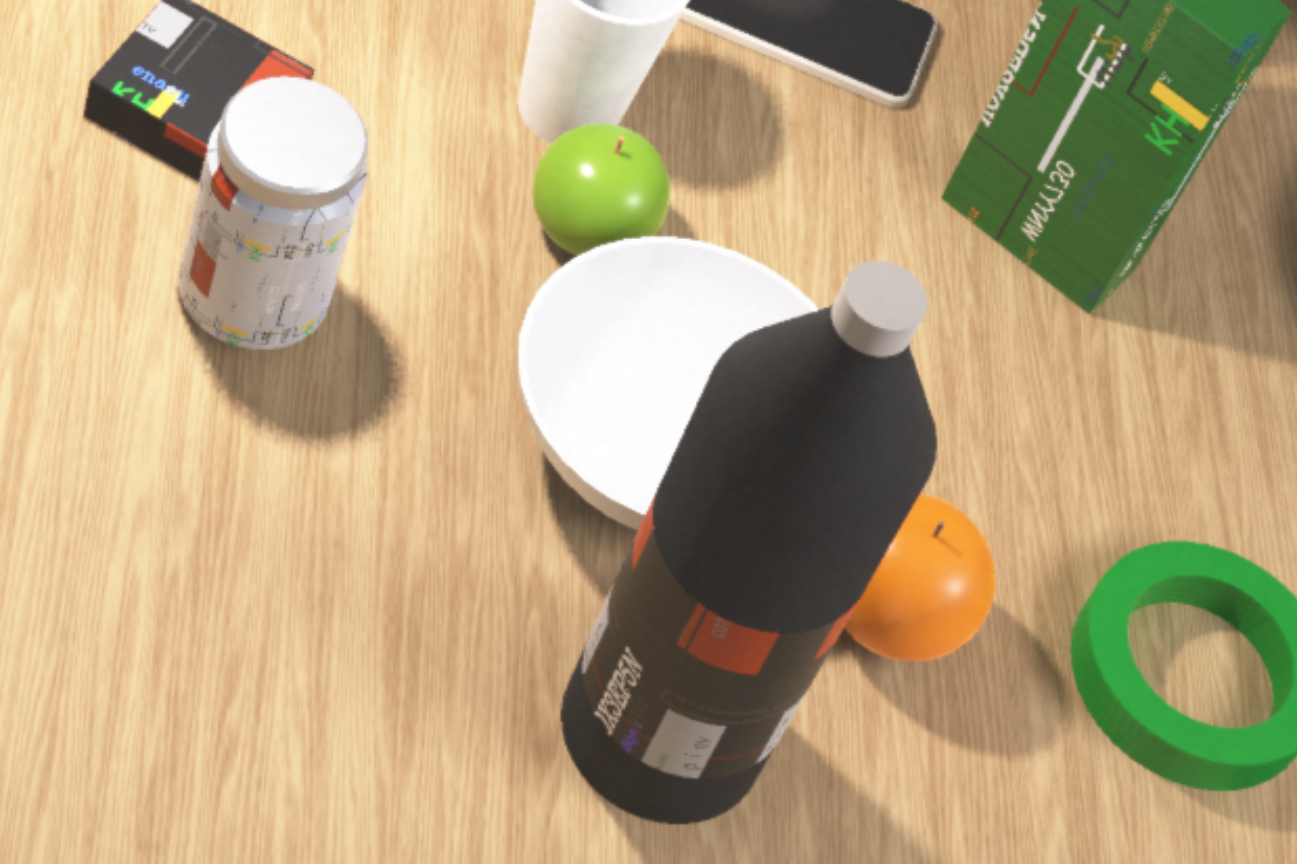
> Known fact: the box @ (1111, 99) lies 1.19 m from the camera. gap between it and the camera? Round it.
1.19 m
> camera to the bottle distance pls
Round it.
0.96 m
